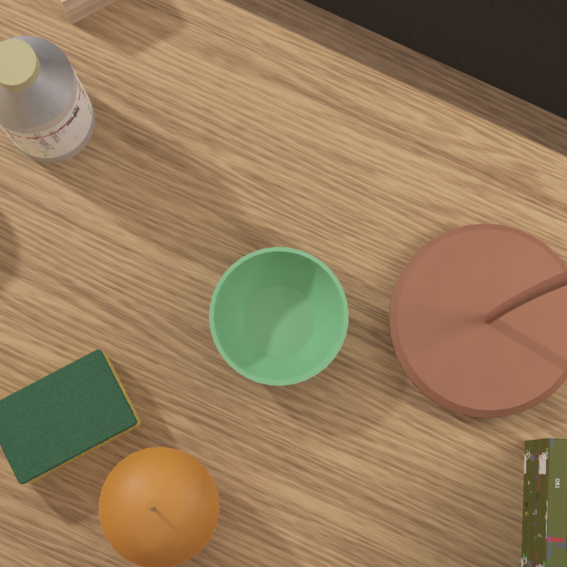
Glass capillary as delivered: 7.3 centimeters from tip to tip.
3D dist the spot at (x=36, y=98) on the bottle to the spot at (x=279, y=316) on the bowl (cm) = 23
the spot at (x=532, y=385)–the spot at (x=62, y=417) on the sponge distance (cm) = 32.6
